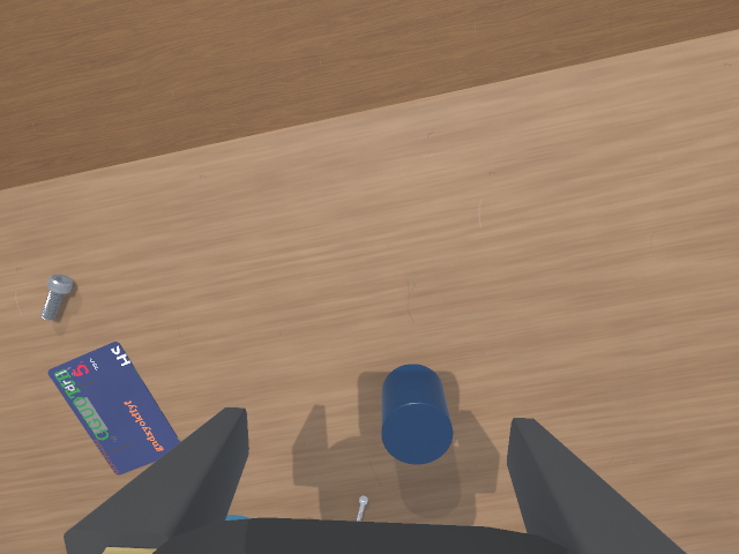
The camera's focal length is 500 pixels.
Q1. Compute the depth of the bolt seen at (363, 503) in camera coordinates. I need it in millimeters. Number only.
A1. 334

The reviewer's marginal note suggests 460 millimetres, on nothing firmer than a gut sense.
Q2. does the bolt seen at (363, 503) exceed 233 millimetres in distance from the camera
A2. yes

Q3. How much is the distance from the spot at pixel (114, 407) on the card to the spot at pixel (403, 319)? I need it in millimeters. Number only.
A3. 197

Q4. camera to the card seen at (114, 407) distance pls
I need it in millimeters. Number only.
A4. 325

